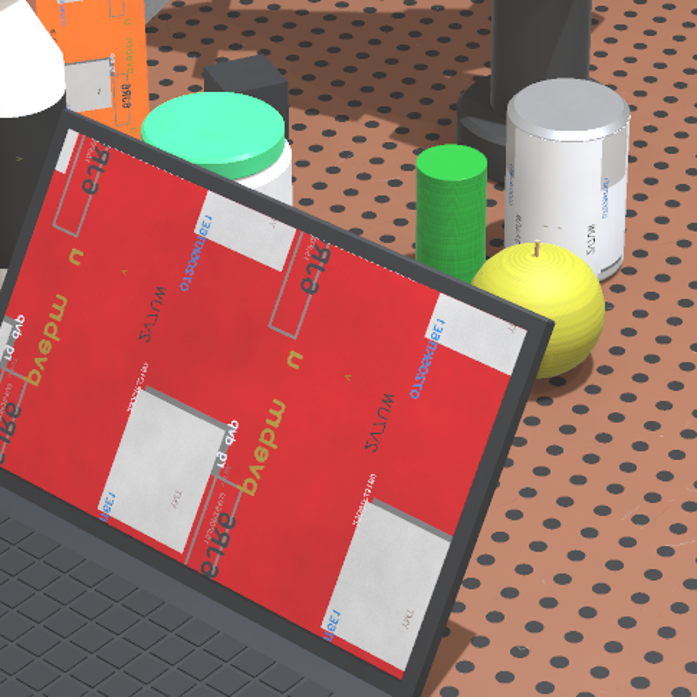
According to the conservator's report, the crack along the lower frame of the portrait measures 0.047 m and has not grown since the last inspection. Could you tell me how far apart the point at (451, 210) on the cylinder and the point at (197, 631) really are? 0.4 m
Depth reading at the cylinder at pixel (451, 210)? 1.8 m
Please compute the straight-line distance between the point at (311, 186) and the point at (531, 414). 0.3 m
